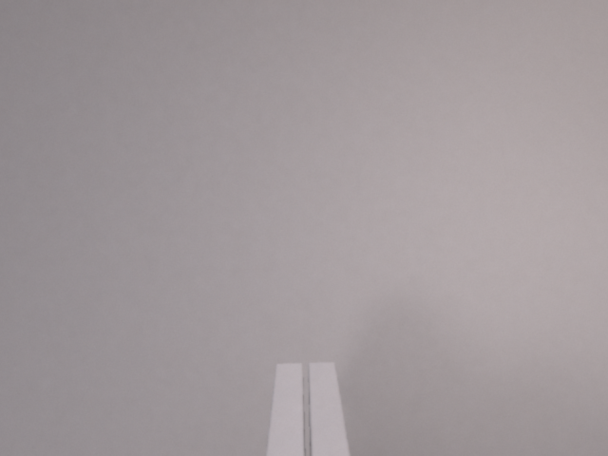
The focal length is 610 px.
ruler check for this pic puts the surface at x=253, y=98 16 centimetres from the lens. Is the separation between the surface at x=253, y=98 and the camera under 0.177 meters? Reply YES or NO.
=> YES
